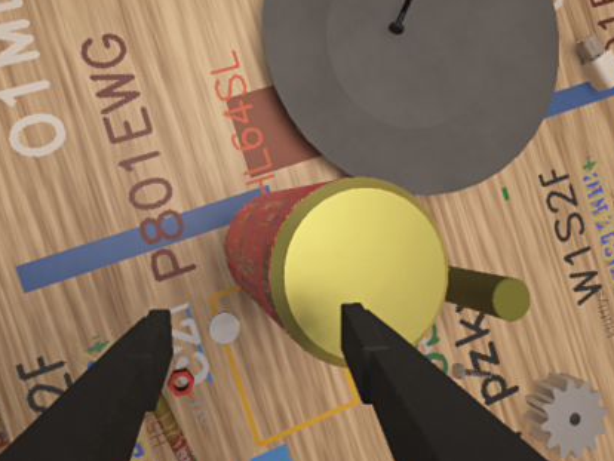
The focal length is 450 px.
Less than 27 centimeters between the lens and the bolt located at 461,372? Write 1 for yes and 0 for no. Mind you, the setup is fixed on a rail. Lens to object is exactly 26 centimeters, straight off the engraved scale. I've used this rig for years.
1
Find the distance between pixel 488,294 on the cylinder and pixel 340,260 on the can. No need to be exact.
11 centimeters
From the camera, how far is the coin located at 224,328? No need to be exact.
23 centimeters
